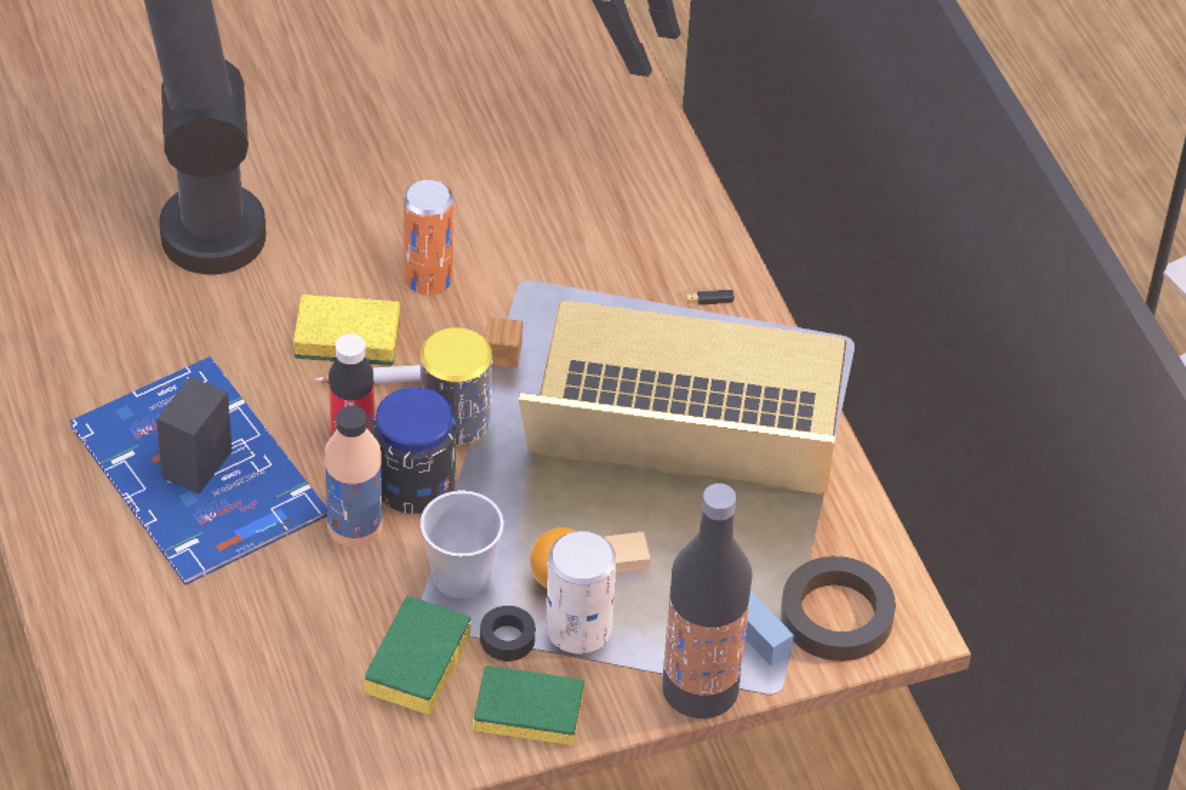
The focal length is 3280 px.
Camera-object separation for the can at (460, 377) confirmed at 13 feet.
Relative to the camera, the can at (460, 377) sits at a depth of 13 feet.
